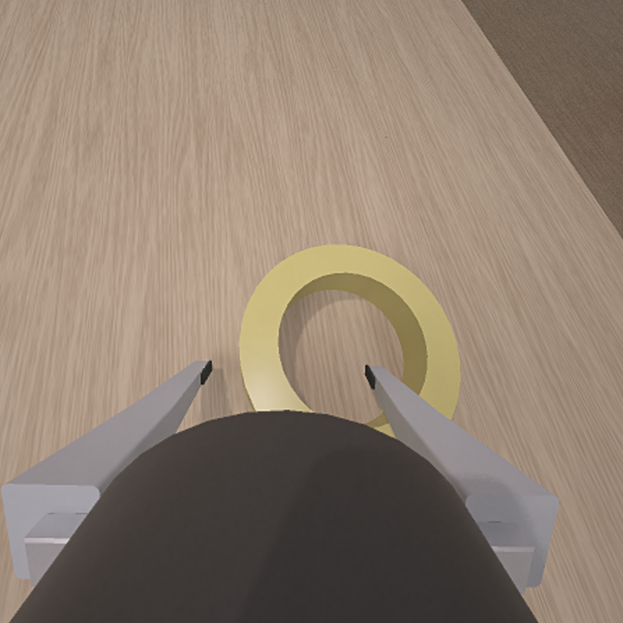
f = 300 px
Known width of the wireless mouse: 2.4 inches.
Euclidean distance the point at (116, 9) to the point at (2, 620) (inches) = 15.3
